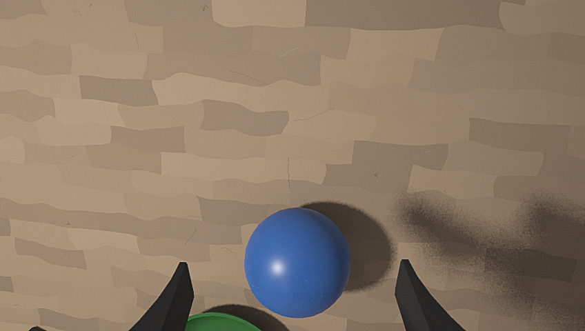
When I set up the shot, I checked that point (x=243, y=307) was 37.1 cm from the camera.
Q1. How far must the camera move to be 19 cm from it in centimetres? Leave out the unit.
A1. 18.1

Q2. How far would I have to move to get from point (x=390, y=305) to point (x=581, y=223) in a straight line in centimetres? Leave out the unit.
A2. 18.5

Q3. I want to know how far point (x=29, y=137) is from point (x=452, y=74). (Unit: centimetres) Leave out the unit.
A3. 40.8

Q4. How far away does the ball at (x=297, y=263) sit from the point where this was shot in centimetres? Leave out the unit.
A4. 25.1

